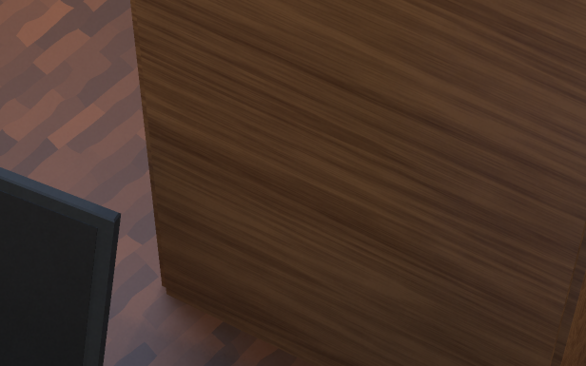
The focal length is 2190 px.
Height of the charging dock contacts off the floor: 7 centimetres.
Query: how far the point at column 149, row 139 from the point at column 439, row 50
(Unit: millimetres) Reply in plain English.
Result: Straight-line distance, the point at column 149, row 139 to the point at column 439, row 50: 262mm.
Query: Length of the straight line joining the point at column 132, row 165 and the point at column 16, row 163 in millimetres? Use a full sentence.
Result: The distance from the point at column 132, row 165 to the point at column 16, row 163 is 73mm.
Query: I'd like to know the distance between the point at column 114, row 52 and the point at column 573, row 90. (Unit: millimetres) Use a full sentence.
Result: The 3D distance between the point at column 114, row 52 and the point at column 573, row 90 comes to 537mm.
